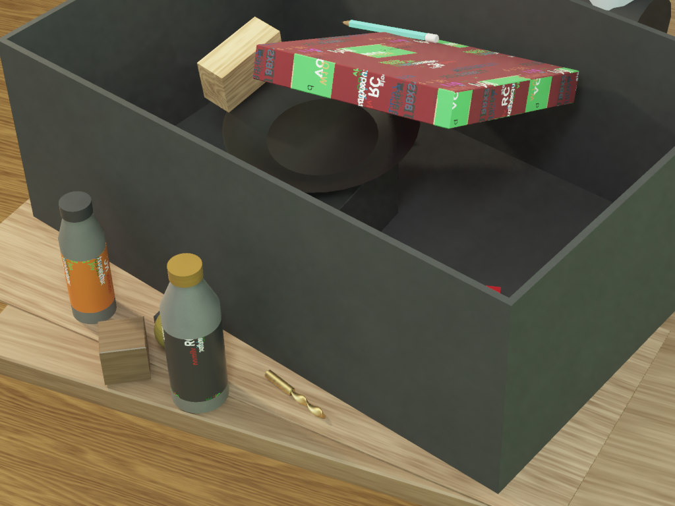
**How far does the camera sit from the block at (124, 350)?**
1.357m

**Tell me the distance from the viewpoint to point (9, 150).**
2.8m

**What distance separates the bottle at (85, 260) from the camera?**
1.392m

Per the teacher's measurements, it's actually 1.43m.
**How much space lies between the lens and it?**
1.43m

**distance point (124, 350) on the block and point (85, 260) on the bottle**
0.101m

